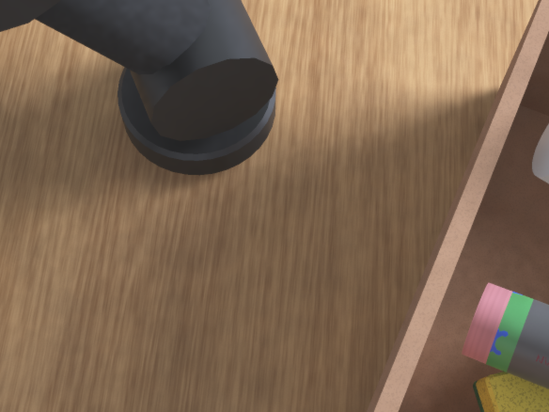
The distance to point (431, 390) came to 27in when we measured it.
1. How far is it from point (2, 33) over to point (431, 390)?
19.8in
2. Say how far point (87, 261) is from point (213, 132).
5.9in
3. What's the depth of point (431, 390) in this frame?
27in
